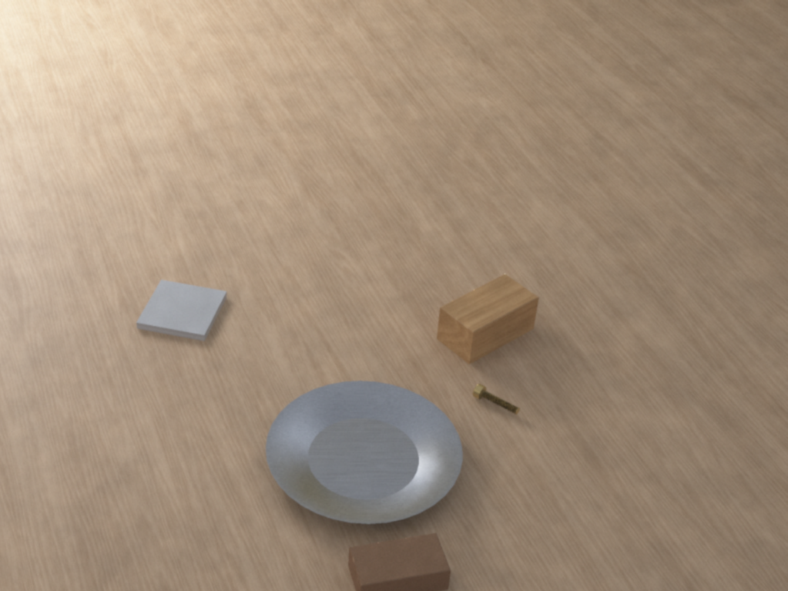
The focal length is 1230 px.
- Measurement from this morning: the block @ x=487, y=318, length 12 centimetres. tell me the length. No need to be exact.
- 12 centimetres.
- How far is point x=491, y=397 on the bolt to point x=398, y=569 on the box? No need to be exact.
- 28 centimetres.
